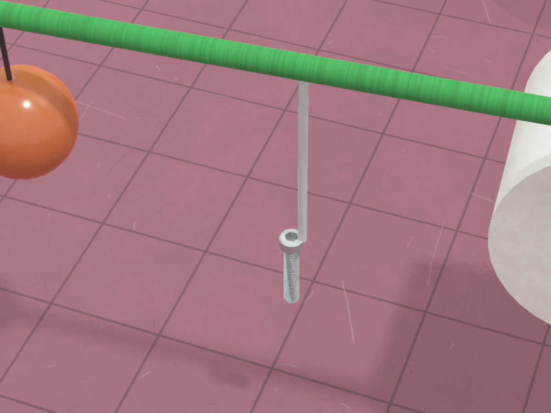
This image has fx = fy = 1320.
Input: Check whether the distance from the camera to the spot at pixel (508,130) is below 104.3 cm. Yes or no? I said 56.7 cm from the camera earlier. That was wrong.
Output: Yes.
